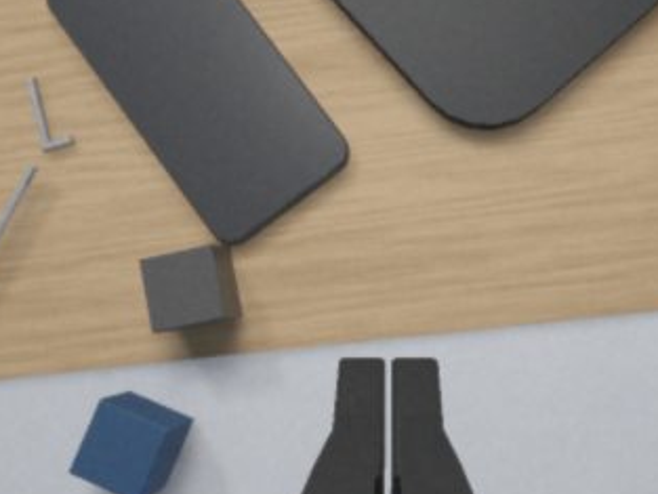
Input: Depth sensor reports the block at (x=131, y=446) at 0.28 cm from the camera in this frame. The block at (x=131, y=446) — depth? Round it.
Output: Roughly 0.28 m. The 0.28 cm figure must have the wrong number or unit.
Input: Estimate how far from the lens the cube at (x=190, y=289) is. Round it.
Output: The camera is 0.28 m from the cube at (x=190, y=289).
